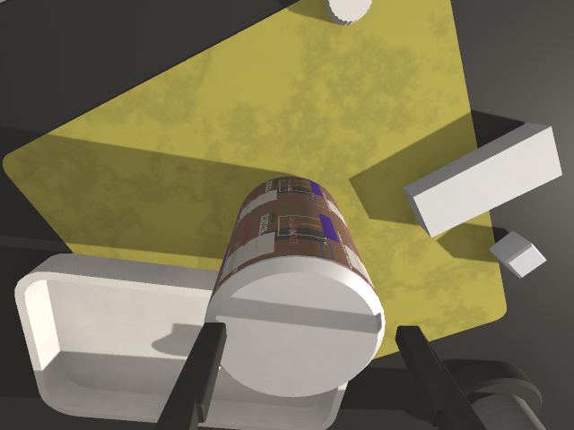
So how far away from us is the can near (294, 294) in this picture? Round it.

Its depth is about 11 cm.

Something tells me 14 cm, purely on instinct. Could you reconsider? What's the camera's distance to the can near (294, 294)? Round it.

That's 11 cm.

